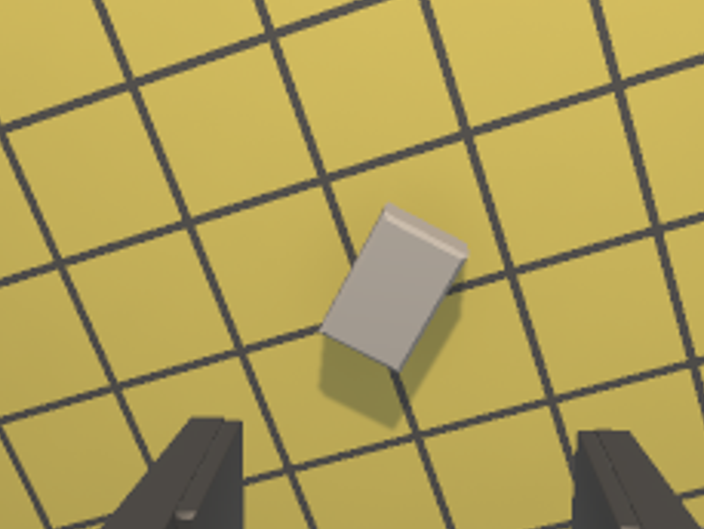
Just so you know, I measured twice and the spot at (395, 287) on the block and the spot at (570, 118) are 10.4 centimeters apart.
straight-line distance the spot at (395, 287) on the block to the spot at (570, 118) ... 10.4 centimeters
